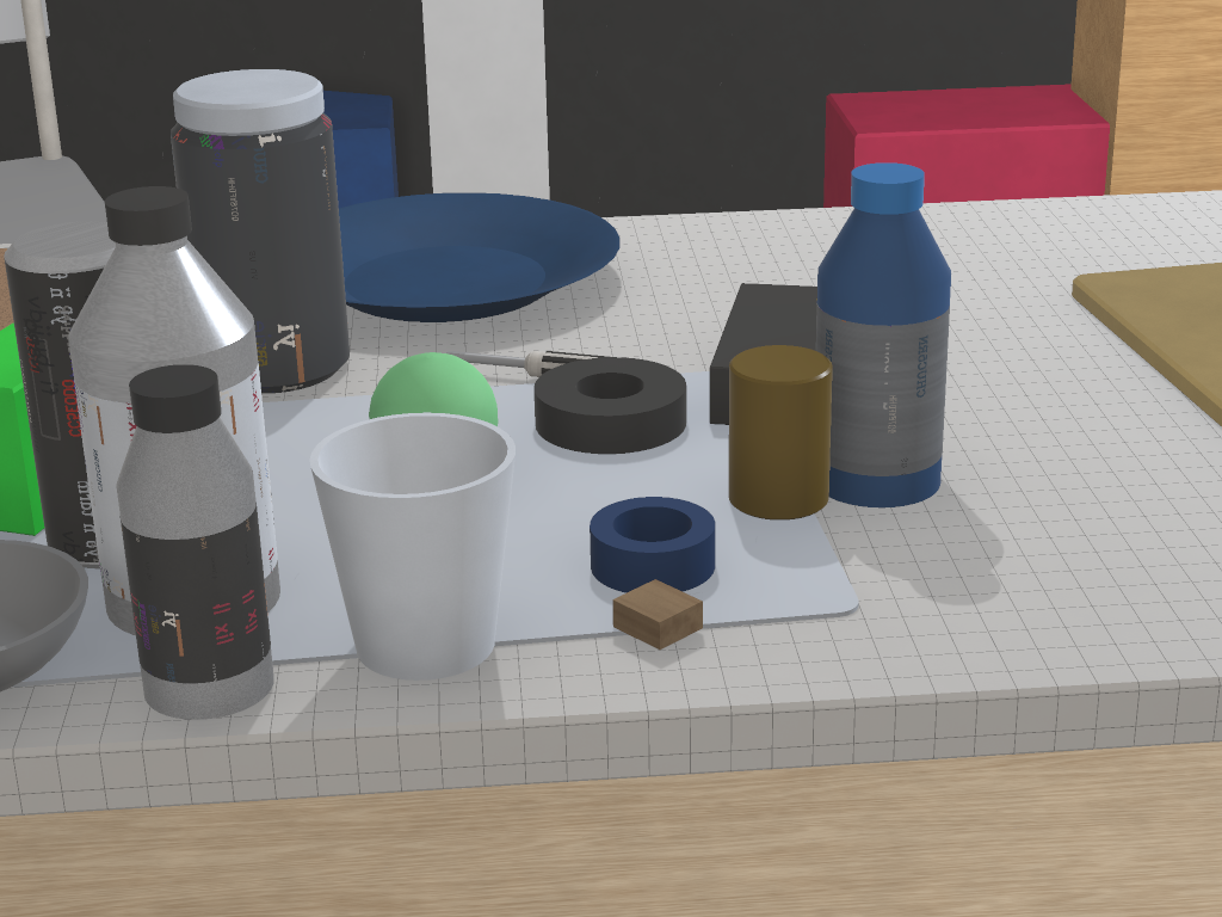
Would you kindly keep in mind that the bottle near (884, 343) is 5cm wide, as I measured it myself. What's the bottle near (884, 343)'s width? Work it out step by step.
Physical size = 5.0 cm (your figure)
There's nothing to calculate: the width is 5.0 cm.
